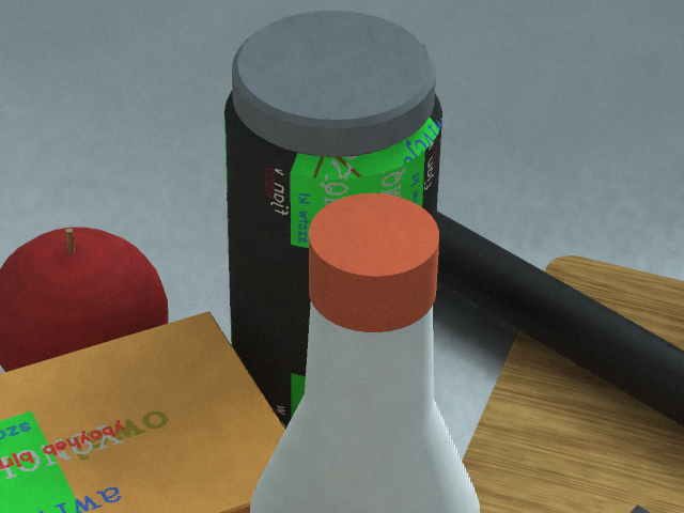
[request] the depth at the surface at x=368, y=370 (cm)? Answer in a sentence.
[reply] The camera sees the surface at x=368, y=370 at a depth of 45.1cm.
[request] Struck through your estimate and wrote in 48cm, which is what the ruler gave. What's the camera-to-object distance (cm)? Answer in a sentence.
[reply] The z-distance from the camera to the surface at x=368, y=370 is 48cm.
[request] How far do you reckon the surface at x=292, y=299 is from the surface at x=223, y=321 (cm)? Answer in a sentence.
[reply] The vector from the surface at x=292, y=299 to the surface at x=223, y=321 has a length of 11.7cm.
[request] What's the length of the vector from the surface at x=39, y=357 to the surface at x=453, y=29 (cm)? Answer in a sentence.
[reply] A straight line from the surface at x=39, y=357 to the surface at x=453, y=29 would be 34.3cm long.
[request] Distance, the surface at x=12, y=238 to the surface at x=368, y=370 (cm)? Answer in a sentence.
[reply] The distance from the surface at x=12, y=238 to the surface at x=368, y=370 is 41cm.
